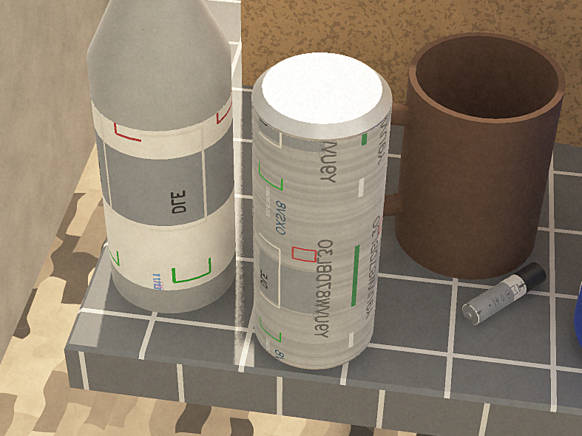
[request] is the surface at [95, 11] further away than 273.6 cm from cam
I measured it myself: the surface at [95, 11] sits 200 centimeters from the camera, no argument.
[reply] No.
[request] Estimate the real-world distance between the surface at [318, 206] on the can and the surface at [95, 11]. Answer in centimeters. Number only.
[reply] 153.4
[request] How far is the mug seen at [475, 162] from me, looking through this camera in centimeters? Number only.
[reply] 61.2
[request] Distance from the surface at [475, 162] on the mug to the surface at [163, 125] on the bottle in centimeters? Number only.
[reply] 15.8
